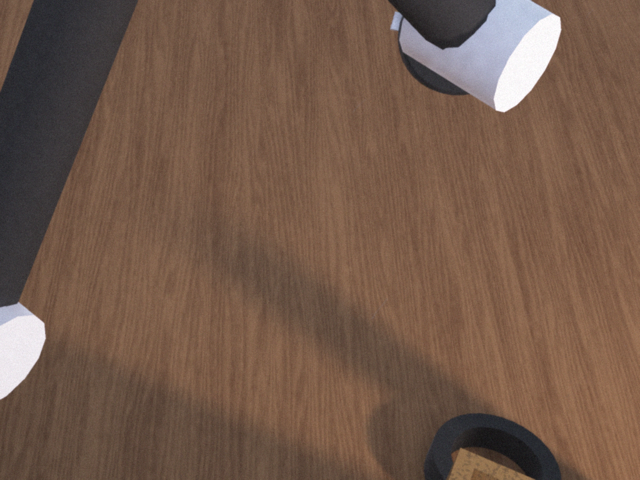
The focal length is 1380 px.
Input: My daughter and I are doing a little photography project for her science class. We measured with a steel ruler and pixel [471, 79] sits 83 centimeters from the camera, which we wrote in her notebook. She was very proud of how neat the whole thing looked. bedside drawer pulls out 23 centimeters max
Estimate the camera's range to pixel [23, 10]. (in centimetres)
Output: ~148 centimeters
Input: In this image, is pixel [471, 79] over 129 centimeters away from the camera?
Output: no
